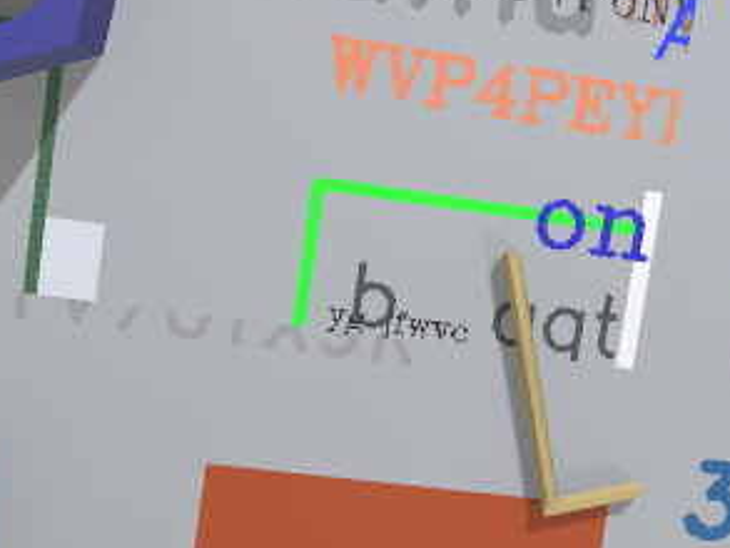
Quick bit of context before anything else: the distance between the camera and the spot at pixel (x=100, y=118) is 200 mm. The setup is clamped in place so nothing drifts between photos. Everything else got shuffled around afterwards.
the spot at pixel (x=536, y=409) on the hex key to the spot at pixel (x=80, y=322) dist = 114 mm
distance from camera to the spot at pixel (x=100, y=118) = 200 mm
